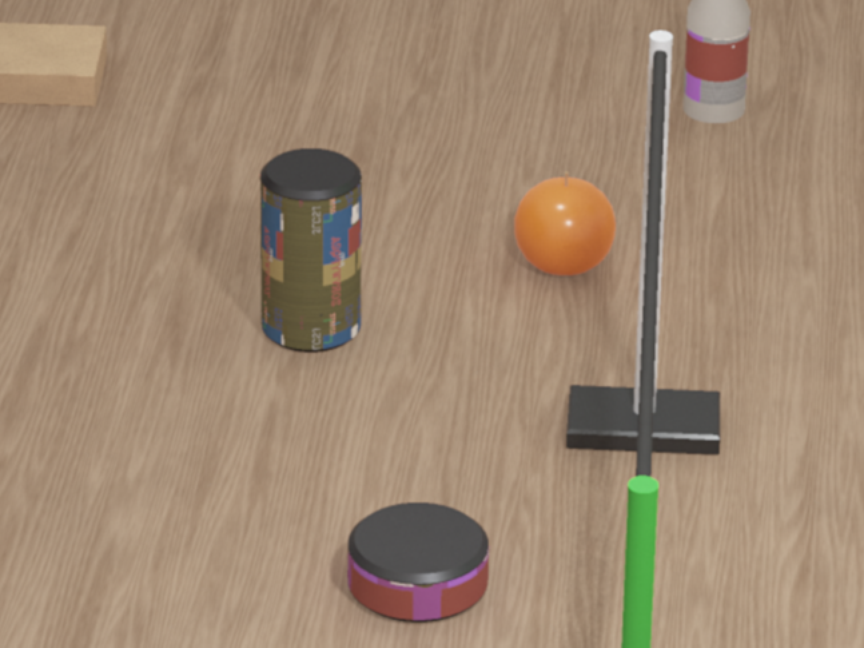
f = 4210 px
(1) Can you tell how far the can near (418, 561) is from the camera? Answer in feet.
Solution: 8.2 ft
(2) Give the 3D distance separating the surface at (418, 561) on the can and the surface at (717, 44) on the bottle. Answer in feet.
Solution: 2.1 ft
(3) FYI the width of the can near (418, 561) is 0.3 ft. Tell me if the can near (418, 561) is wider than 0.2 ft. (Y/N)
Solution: Y
